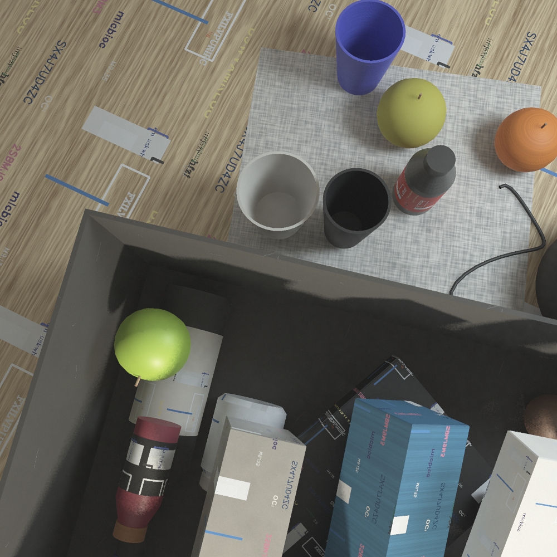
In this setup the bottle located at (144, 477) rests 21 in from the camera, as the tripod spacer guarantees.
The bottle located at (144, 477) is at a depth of 21 in.
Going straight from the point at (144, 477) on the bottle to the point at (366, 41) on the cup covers 23 in.
